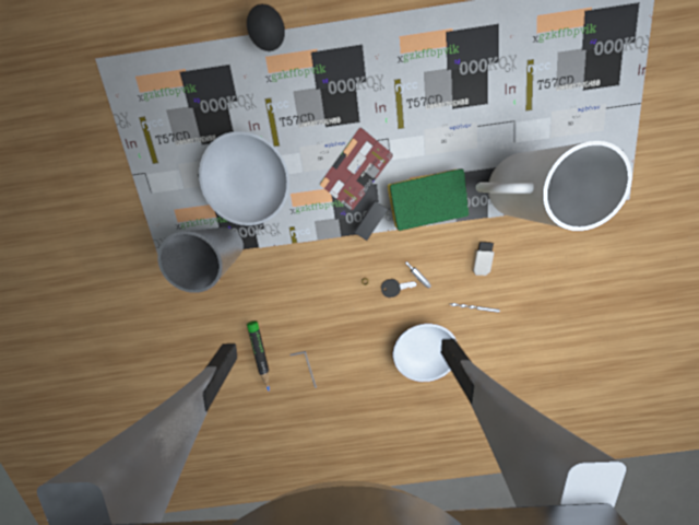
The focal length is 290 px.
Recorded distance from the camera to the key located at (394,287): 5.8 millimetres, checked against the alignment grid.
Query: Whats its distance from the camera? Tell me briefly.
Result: 5.8 millimetres can't be right. It looks like about 409 millimetres.
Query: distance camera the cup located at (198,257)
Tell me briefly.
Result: Depth: 363 millimetres.
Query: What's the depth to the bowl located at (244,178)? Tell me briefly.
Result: 366 millimetres from the camera.
